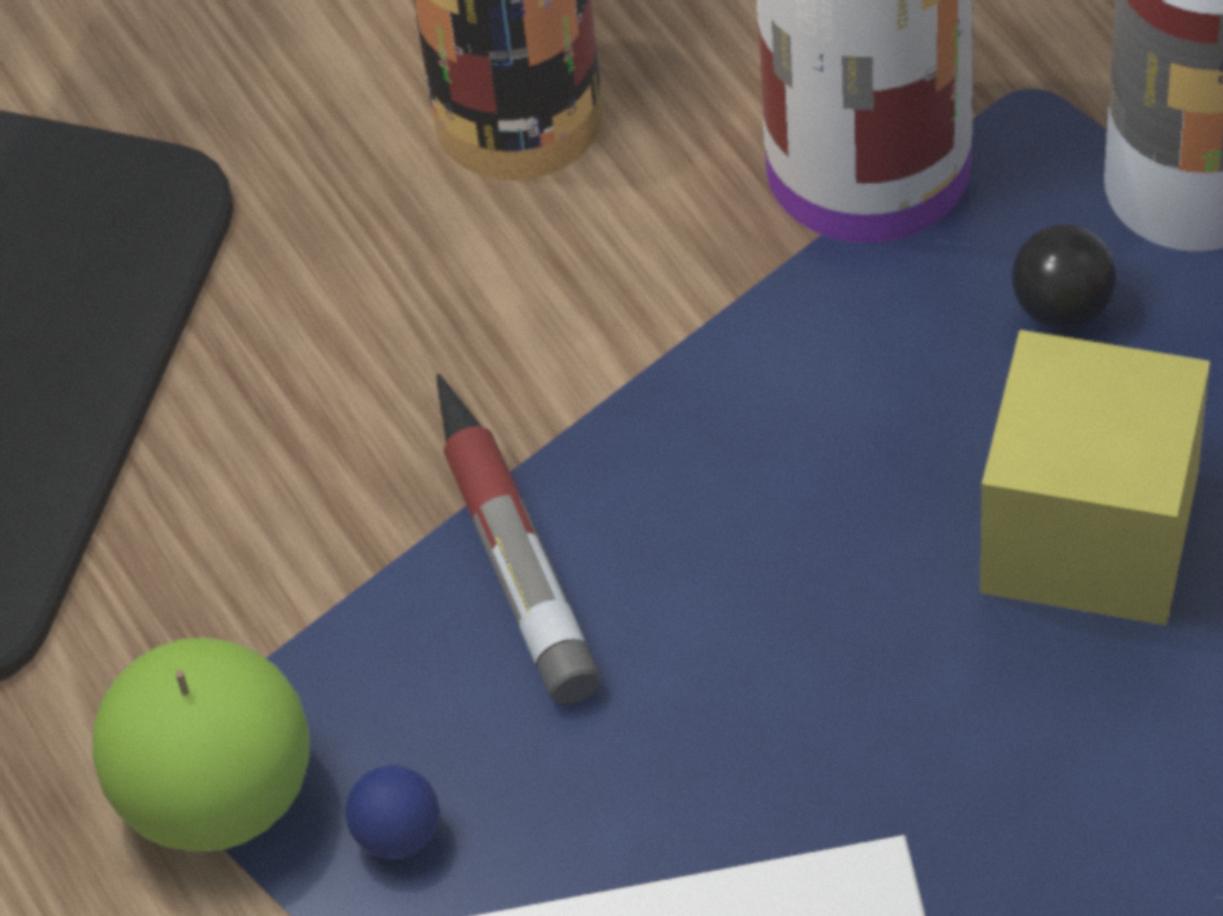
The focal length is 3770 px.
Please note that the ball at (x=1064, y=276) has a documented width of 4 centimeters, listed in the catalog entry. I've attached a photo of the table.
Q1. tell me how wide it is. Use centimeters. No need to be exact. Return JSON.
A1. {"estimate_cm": 4}

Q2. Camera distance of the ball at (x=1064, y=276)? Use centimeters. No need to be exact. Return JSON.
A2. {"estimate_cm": 147}

